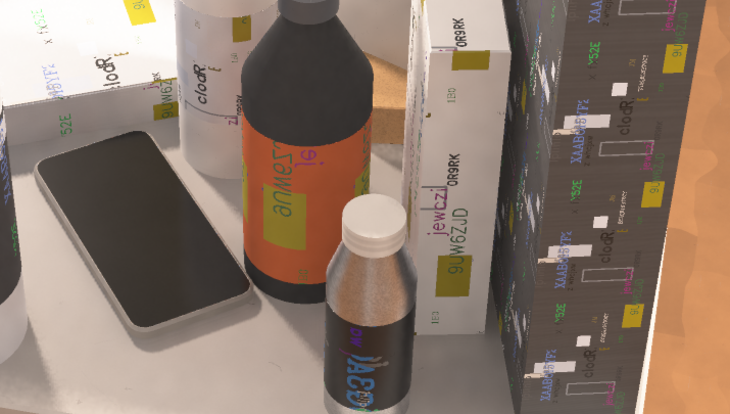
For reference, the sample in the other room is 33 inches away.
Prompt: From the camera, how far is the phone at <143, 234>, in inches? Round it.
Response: 46

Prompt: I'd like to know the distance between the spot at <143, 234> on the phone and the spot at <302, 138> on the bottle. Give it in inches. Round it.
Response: 6

